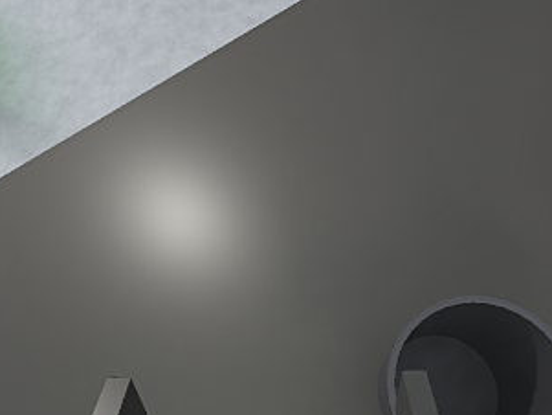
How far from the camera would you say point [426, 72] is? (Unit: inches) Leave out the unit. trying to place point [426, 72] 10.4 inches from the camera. 13.8
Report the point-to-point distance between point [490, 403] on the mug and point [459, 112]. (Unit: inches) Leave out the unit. 8.3
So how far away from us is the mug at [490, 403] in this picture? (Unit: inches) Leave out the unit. 9.3
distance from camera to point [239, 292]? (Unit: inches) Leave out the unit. 11.9
